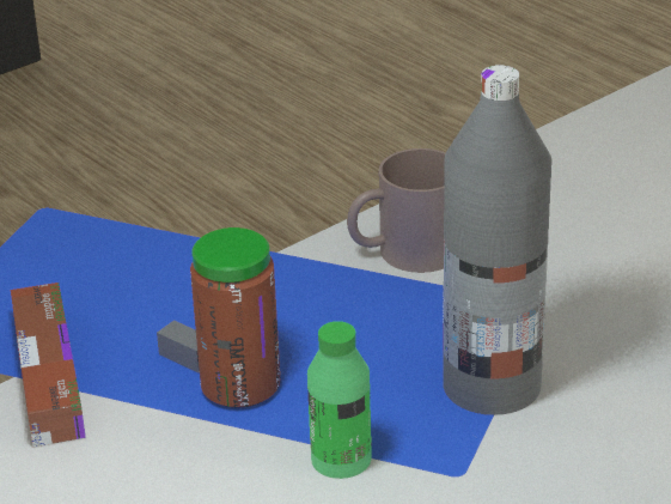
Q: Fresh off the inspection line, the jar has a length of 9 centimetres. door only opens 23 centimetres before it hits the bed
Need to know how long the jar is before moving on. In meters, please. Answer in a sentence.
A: The true length of the jar, not its pixel size, is 0.09m.
